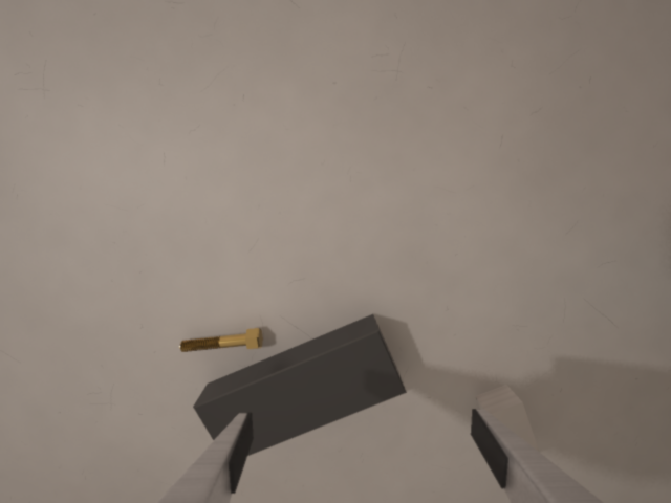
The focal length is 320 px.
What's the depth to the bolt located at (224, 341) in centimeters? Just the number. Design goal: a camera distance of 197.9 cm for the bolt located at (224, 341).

20.6

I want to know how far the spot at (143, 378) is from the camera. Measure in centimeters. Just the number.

22.1

